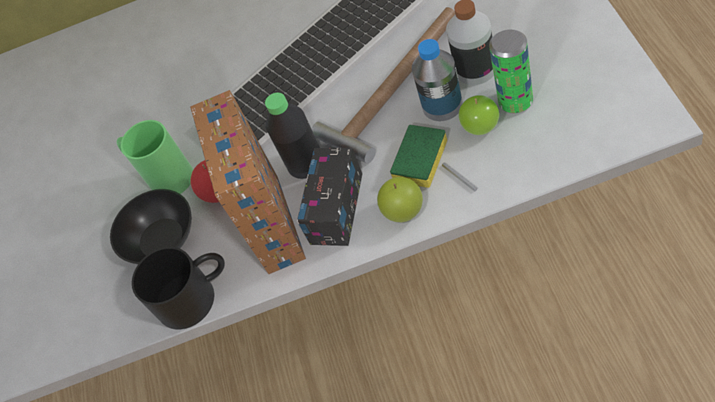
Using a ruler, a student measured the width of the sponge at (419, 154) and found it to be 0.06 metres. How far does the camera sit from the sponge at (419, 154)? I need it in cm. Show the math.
True size ≈ 6.0 cm, as given
Endpoints: (399, 146), (439, 161)
Apparent size = √((439 − 399)² + (161 − 146)²) = 43 px
Focal length ≈ 860 px
Depth = focal length × true size ÷ apparent size = 860 × 6.0 ÷ 43 = 120.0 cm
